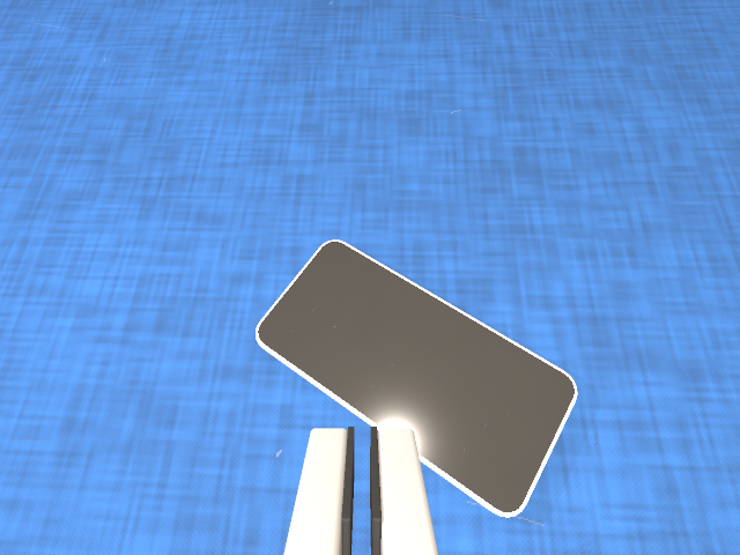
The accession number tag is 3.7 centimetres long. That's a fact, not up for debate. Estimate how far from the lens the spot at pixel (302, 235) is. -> 26.1 centimetres.
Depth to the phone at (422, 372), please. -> About 21.5 centimetres from the camera.
